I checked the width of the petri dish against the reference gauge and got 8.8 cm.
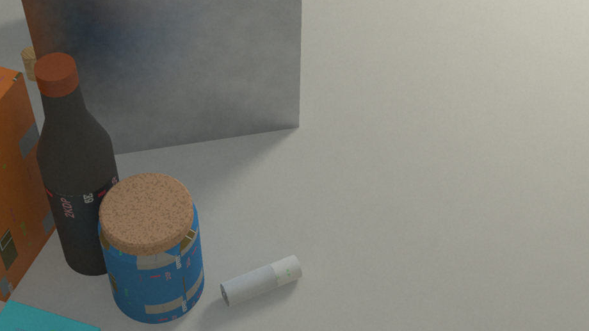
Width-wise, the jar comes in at 7.6 cm.
